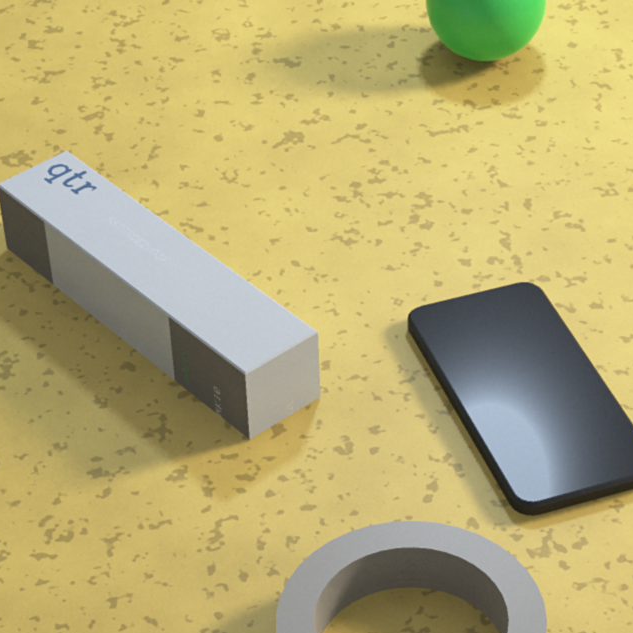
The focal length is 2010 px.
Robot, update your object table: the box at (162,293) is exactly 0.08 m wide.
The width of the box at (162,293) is 0.08 m.
